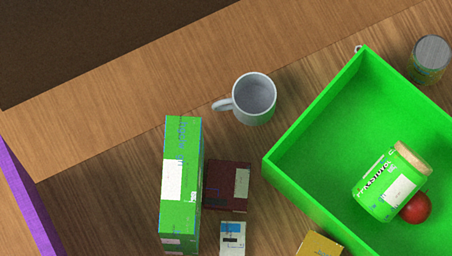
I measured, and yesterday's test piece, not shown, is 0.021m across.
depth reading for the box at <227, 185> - 3.04m
